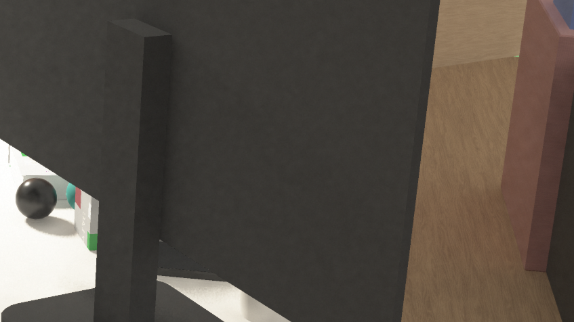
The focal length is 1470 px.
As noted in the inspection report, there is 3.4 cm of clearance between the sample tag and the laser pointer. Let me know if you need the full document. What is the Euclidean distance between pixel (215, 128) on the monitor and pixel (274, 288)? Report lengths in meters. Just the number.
0.13
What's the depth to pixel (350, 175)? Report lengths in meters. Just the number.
0.98
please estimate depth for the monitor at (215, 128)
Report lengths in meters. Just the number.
1.1
